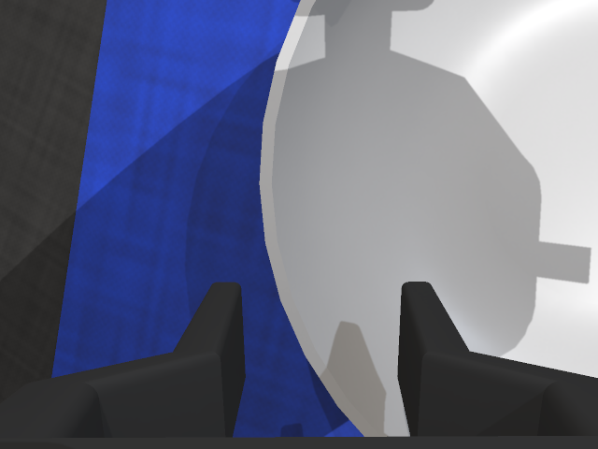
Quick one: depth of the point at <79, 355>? 8.2 inches
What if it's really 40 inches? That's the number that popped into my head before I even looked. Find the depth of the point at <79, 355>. 8.2 inches
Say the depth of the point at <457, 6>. 5.5 inches
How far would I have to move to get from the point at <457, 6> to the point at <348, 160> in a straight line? 1.8 inches
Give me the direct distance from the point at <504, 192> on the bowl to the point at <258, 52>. 3.1 inches
